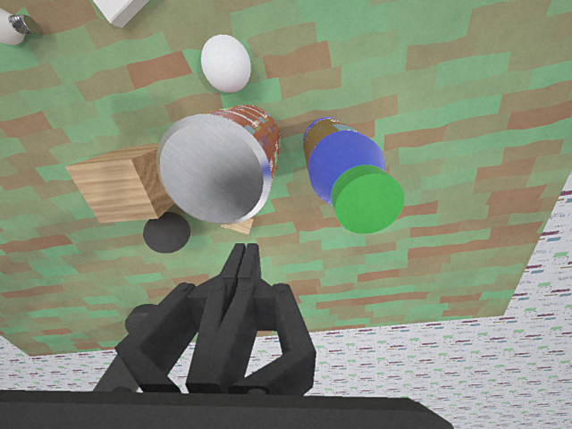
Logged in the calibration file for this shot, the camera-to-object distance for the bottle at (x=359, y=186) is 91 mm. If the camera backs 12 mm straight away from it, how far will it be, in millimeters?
103 mm
